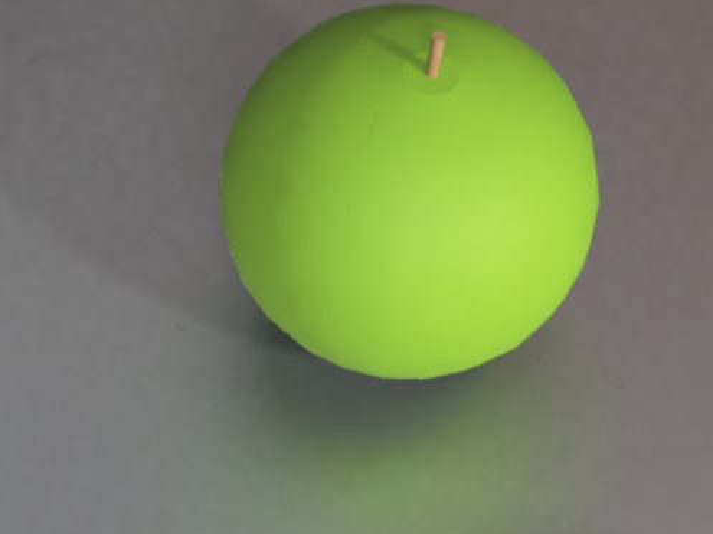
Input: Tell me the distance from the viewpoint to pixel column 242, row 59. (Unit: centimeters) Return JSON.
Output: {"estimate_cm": 54.4}
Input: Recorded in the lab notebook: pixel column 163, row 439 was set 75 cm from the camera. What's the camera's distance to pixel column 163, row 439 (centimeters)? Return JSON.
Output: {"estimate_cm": 75}
